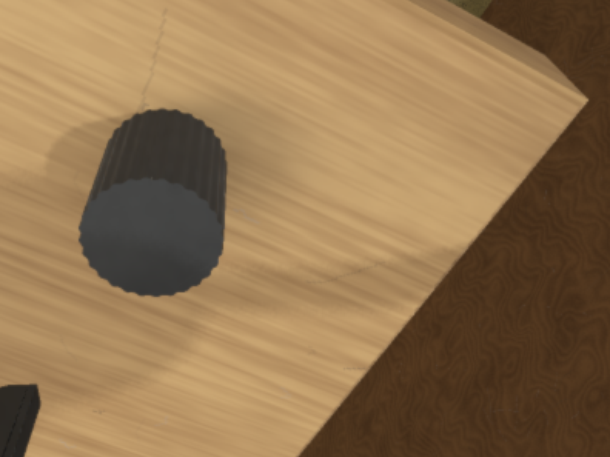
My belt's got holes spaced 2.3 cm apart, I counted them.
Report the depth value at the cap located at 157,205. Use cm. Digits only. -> 12.7
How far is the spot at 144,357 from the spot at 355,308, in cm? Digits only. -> 5.4
